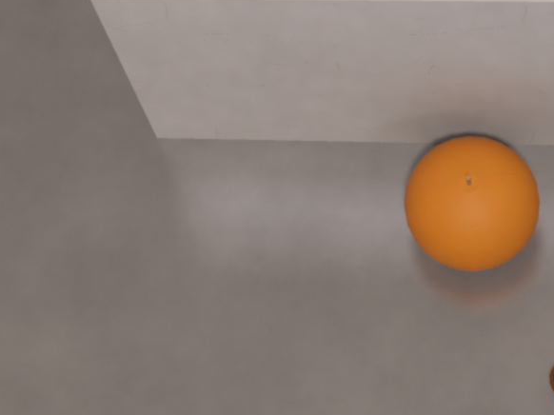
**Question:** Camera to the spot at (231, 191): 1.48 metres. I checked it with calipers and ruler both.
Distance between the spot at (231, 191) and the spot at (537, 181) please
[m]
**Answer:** 0.19 metres

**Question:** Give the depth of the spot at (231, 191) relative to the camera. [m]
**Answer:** 1.48 metres

